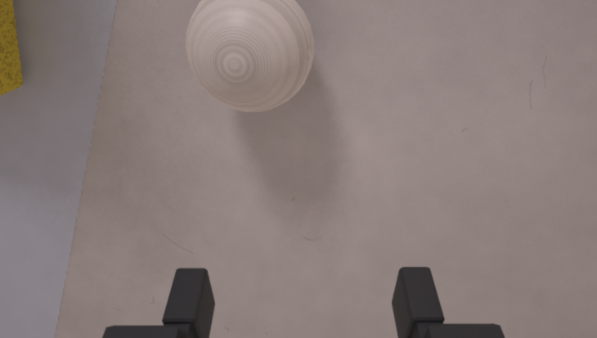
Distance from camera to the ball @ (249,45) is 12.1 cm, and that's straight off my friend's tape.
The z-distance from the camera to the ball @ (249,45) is 12.1 cm.
